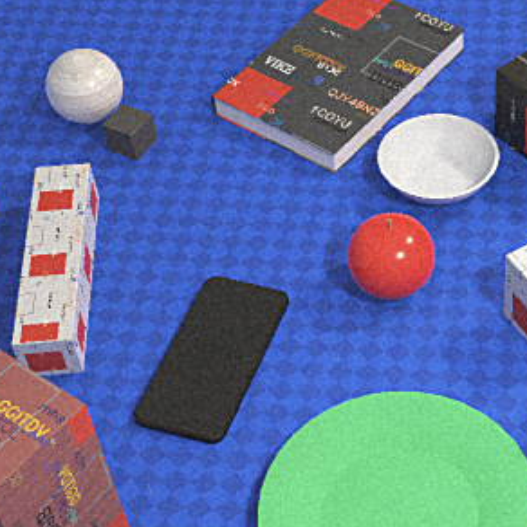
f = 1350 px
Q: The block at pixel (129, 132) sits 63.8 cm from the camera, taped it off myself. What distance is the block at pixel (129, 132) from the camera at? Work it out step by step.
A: Distance from the camera ≈ 63.8 cm, as given
There's nothing to calculate: the depth is 63.8 cm.
